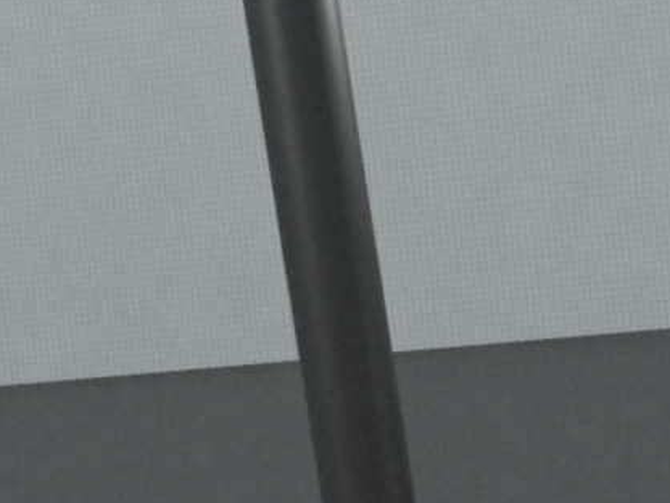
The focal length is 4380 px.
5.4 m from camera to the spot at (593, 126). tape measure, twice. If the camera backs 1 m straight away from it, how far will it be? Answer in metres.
6.4

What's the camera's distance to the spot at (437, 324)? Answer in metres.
5.52

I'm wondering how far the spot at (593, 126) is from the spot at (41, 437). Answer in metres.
0.88

